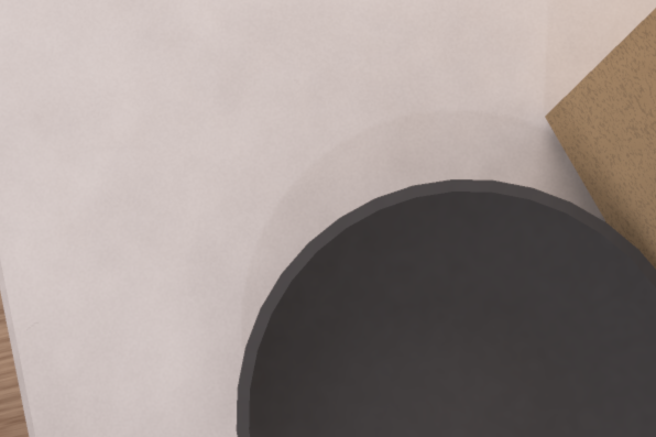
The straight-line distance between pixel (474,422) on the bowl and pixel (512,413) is 10 millimeters.
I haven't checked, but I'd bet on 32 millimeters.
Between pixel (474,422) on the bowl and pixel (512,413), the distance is 10 millimeters.
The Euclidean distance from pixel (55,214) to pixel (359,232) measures 82 millimeters.
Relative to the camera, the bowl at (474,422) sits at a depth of 309 millimeters.
